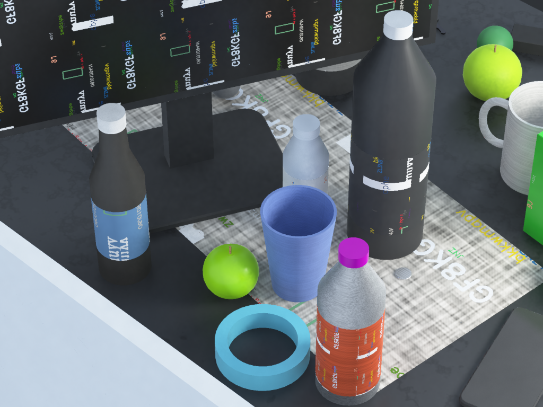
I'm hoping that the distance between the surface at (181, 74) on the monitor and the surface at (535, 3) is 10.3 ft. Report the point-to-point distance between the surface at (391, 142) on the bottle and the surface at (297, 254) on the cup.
~0.5 ft
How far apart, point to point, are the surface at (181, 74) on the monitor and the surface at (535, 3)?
~5.8 ft
